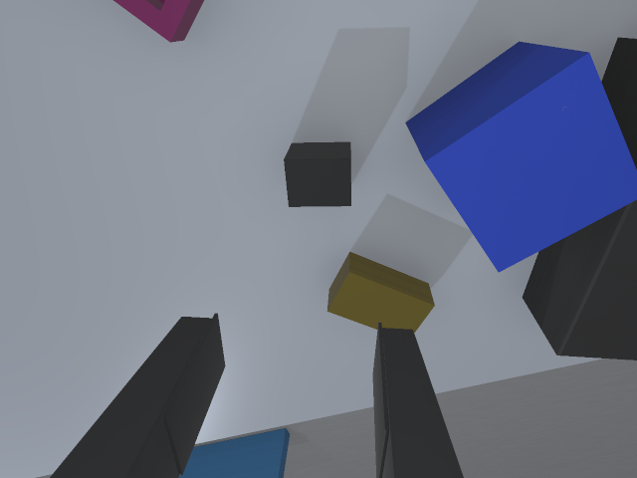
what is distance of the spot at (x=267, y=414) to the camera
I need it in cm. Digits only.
30.7
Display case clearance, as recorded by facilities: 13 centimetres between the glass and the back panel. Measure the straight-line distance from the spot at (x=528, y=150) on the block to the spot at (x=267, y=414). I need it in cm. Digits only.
26.7
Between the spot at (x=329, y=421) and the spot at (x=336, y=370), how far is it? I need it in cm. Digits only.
111.1
